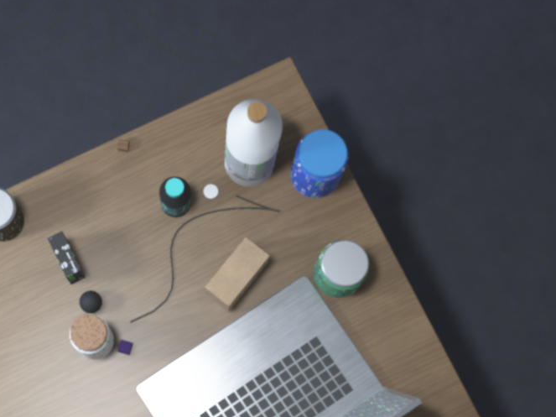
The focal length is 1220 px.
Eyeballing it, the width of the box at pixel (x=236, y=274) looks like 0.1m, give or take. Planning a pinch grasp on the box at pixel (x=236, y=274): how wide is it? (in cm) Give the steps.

Distance ≈ 205.3 cm
Endpoints: (224, 264), (249, 284)
Size in the image = sqrt((249 - 224)^2 + (284 - 264)^2) = 32 px
True size = distance * size in the image / focal length = 205.3 * 32 / 1220 = 5.4 cm
